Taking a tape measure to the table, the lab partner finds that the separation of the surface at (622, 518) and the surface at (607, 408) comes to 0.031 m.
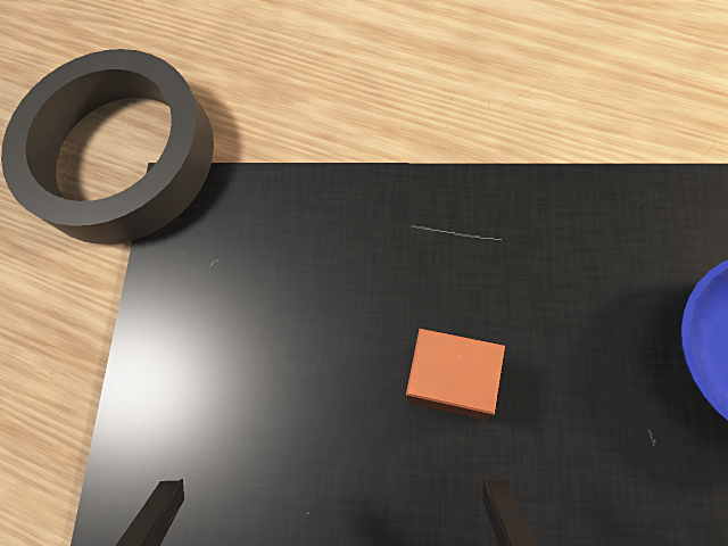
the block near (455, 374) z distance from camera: 0.151 m
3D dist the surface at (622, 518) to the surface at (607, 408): 0.031 m
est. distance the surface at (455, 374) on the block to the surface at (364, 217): 0.071 m
